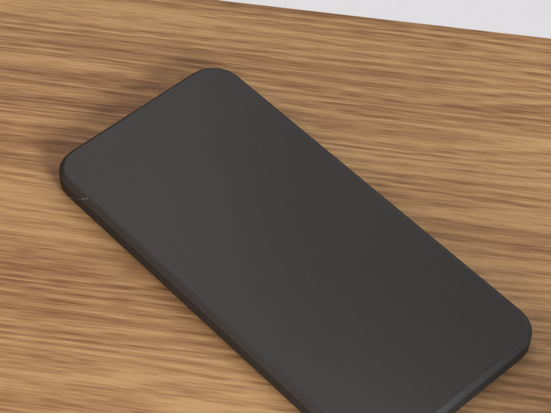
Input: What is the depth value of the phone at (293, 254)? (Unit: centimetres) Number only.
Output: 61.1
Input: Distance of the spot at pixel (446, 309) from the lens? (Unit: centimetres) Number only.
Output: 59.9
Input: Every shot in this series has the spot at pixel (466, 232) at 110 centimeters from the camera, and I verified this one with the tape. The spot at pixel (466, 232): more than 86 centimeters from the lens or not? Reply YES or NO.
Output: YES
